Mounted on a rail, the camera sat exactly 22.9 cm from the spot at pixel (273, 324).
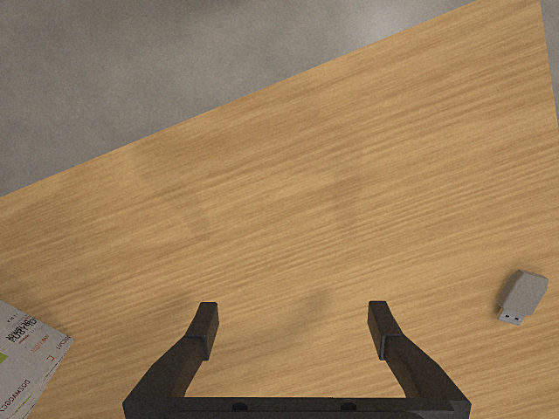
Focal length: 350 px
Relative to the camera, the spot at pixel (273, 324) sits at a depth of 22.9 cm.
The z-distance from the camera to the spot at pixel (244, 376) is 24.3 cm.
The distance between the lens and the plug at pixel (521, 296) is 20.9 cm.
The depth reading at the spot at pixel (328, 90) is 18.3 cm.
